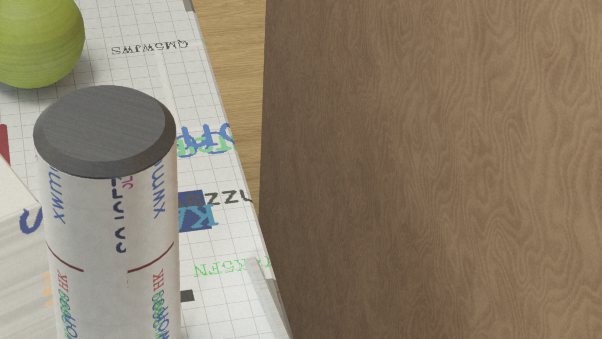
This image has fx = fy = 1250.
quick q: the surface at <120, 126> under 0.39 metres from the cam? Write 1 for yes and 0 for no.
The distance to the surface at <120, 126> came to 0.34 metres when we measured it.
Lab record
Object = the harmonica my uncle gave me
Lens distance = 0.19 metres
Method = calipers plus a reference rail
1
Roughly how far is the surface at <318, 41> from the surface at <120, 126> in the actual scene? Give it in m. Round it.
0.49 metres
